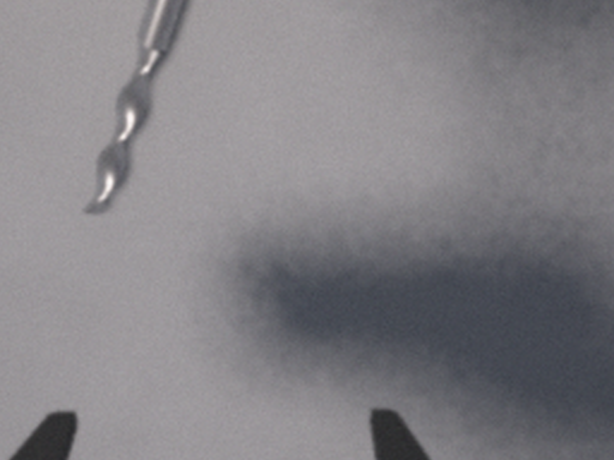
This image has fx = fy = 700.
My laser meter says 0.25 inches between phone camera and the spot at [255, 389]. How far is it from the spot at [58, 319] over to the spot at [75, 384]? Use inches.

Roughly 1.1 inches

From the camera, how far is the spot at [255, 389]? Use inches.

Roughly 9.6 inches. The 0.25 inches figure must have the wrong number or unit.

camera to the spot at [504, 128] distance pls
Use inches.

Roughly 7.8 inches

